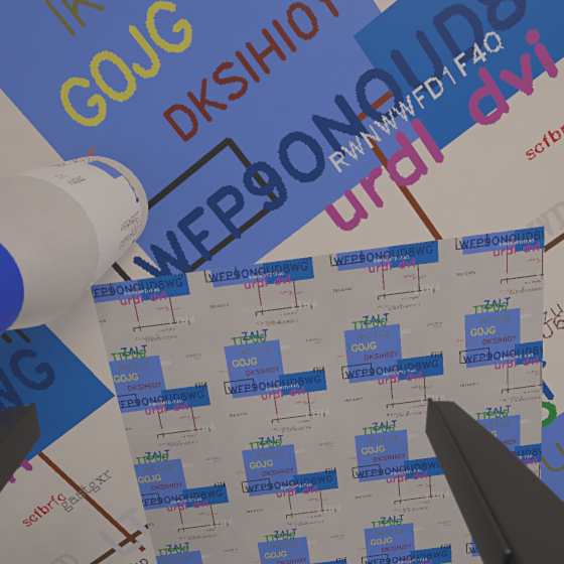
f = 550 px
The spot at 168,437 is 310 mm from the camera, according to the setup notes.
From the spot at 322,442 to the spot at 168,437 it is 87 mm.
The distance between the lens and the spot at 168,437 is 310 mm.
